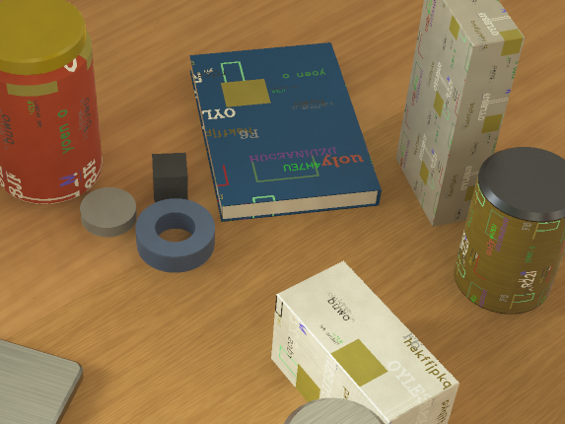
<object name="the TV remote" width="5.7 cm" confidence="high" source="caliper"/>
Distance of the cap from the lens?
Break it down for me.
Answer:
True span ≈ 4.5 cm
Endpoints: (80, 212), (135, 212)
Span in pixels = 135 − 80 = 55 px
Focal length ≈ 1150 px
Depth = focal length × true span / span in pixels = 1150 × 4.5 / 55 = 94.1 cm
